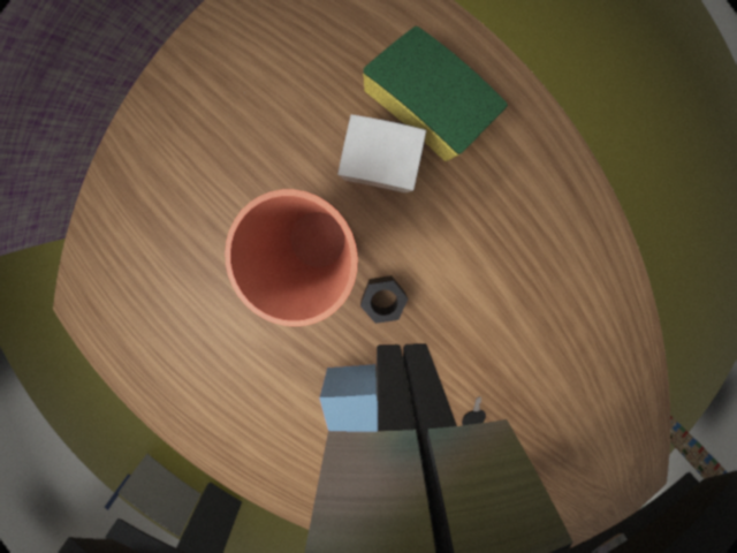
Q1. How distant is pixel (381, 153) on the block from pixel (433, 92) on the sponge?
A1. Approx. 6 centimetres.

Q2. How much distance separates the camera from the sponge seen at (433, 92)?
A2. Approx. 15 centimetres.

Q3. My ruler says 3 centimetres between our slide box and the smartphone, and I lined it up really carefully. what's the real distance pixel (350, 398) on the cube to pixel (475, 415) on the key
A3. Approx. 15 centimetres.

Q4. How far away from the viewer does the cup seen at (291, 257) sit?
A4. Approx. 21 centimetres.

